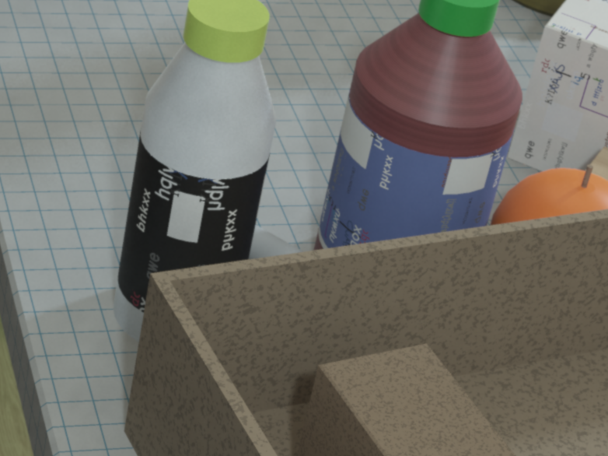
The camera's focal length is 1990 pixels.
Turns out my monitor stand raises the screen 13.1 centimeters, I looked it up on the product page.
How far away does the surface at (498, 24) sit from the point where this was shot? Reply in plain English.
Measured from the camera, the surface at (498, 24) is 105.1 centimeters away.
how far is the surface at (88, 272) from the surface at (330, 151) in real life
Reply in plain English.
The surface at (330, 151) and the surface at (88, 272) are 15.6 centimeters apart.
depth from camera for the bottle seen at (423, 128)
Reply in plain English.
The bottle seen at (423, 128) has a depth from the camera of 77.5 centimeters.
